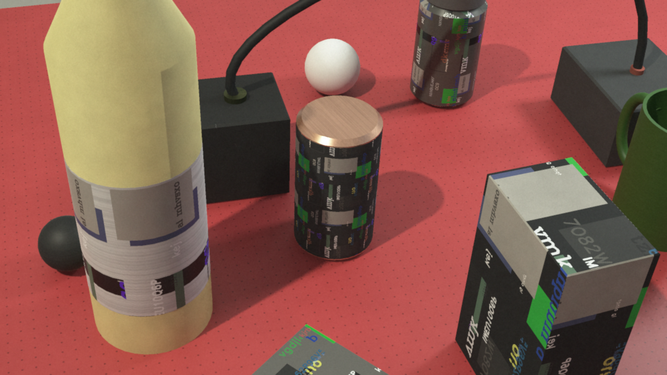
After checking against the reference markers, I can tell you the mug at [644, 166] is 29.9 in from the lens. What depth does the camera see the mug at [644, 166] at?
29.9 in.
